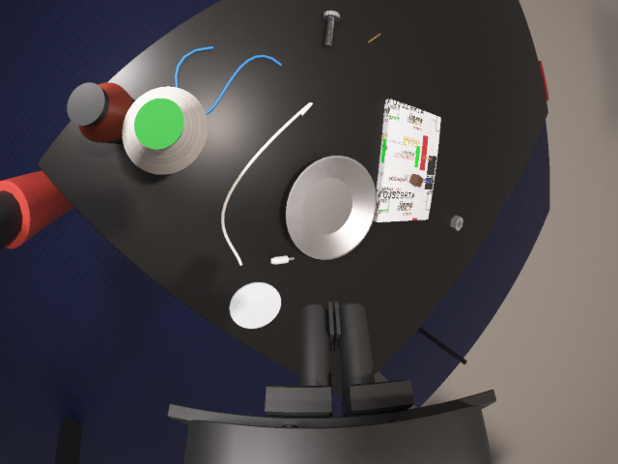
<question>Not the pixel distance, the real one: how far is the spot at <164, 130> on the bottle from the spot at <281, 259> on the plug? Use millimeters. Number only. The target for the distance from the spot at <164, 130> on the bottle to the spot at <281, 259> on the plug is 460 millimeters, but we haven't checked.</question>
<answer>287</answer>
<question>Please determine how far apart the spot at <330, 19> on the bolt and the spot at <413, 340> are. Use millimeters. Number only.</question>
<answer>2828</answer>
